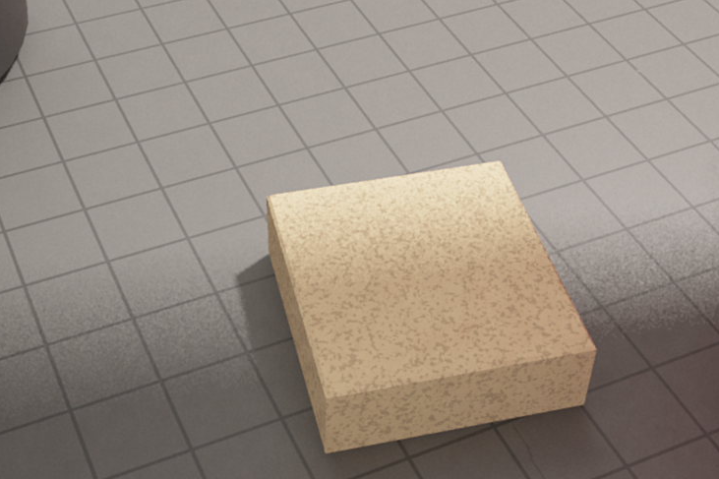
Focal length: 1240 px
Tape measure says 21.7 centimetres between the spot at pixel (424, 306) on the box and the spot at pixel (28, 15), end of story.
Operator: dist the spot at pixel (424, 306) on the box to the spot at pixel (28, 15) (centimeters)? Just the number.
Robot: 21.7
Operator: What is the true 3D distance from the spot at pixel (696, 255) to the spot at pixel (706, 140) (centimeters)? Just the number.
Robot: 5.6
